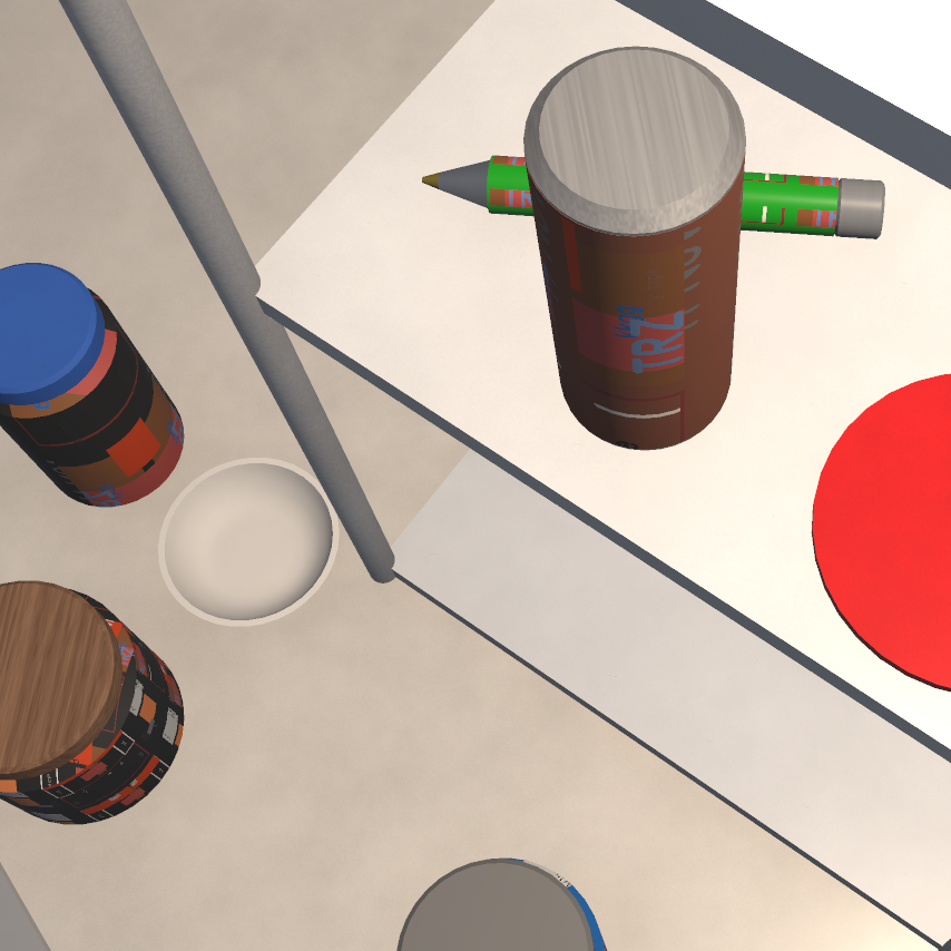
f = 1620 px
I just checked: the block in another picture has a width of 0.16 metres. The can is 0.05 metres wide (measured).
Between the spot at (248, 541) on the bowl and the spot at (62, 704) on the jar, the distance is 0.144 metres.
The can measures 0.05 metres across.
